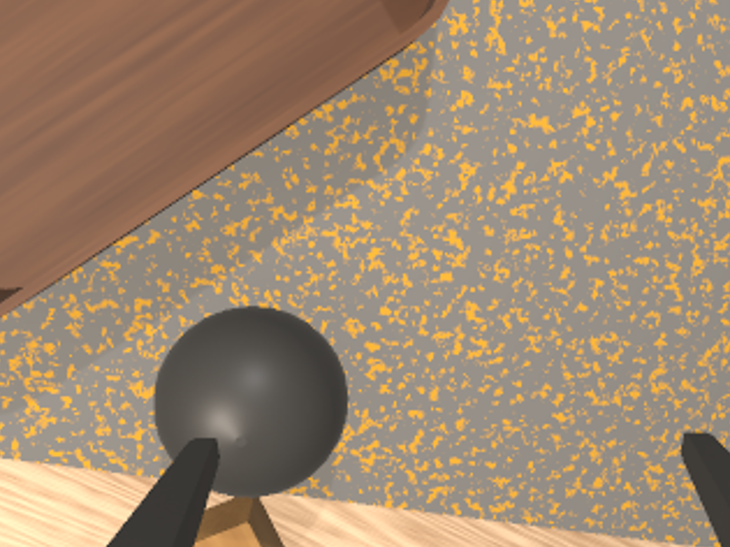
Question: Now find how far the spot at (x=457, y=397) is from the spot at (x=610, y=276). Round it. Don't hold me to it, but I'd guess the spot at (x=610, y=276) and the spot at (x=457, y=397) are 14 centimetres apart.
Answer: 8 centimetres

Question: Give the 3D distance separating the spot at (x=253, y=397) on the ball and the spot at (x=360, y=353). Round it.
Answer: 7 centimetres

